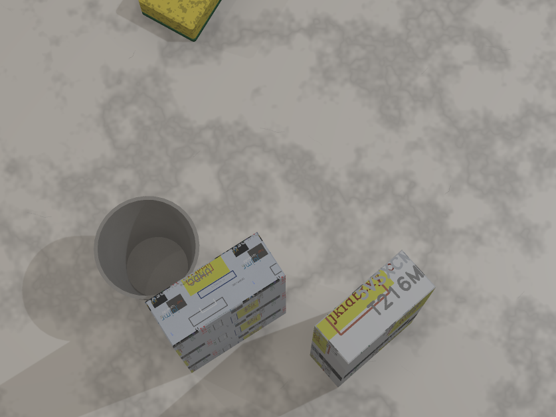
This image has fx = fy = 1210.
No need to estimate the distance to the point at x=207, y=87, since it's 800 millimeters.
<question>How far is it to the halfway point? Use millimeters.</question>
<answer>400 millimeters</answer>
